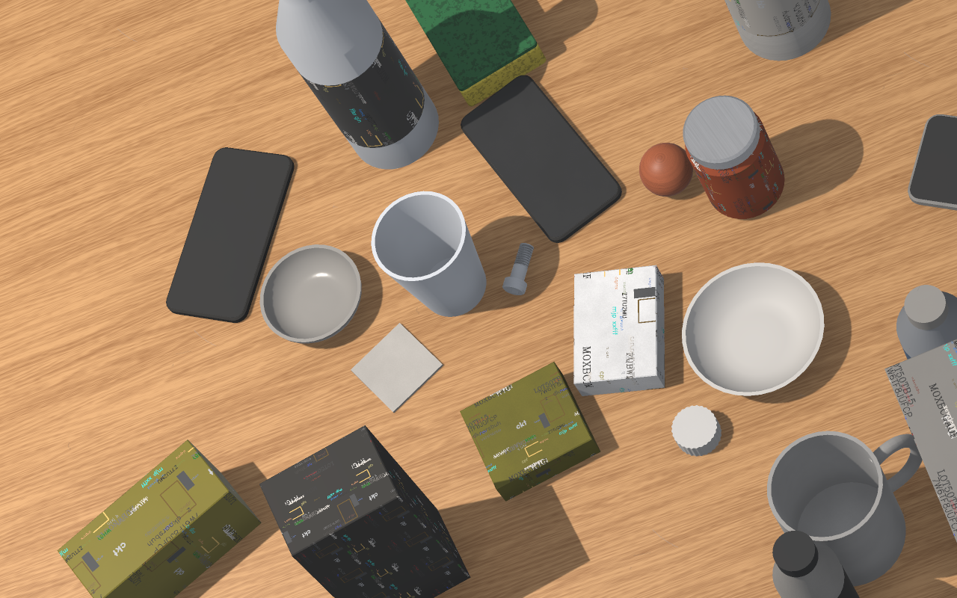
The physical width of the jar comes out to 0.06 m.
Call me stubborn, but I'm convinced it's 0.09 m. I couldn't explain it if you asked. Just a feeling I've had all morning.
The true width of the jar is 0.06 m.
